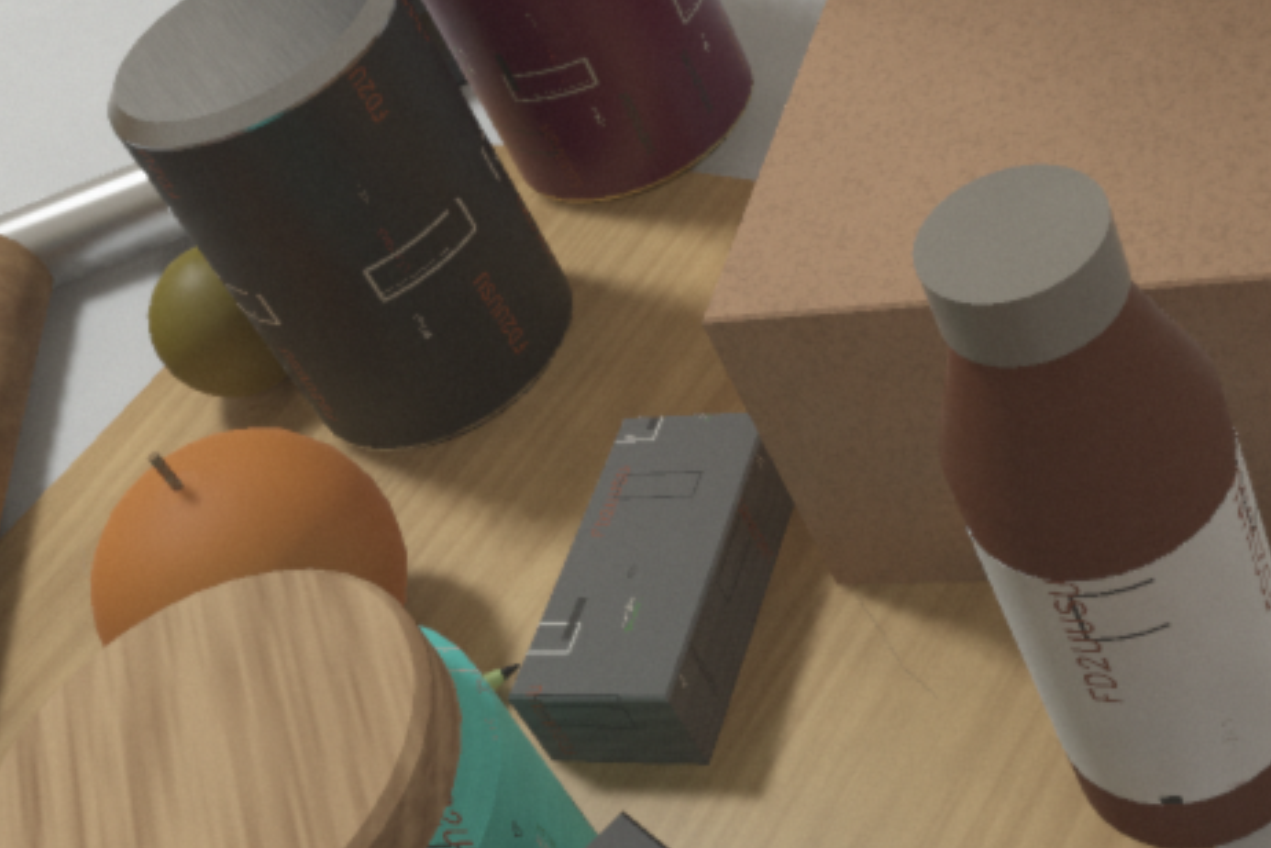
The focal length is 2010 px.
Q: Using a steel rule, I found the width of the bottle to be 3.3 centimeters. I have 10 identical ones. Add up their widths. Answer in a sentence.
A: It works out to 33 centimeters.
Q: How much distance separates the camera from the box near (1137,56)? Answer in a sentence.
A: It's 30.1 centimeters away.
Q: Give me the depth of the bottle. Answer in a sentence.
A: The depth is 22.8 centimeters.
